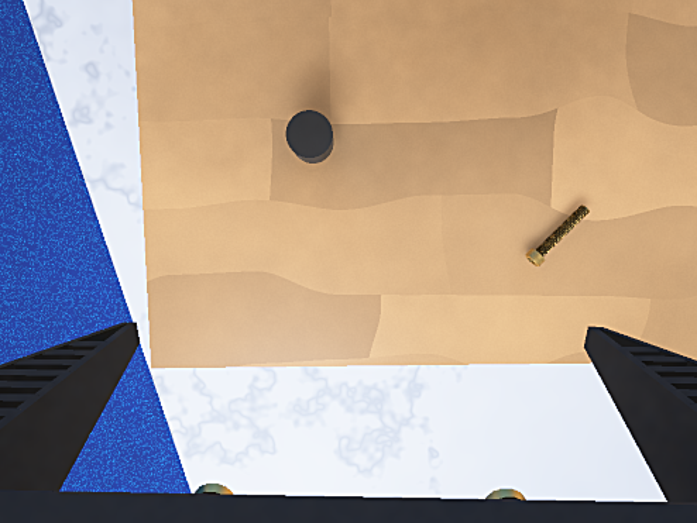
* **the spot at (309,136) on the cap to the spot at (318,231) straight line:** 4.6 cm.
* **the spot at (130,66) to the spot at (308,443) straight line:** 18.4 cm.
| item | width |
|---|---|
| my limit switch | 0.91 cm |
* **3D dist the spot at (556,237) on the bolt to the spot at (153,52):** 19 cm.
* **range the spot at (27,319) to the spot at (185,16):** 105.4 cm.
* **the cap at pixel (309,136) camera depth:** 18.9 cm.
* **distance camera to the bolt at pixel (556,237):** 21.6 cm.
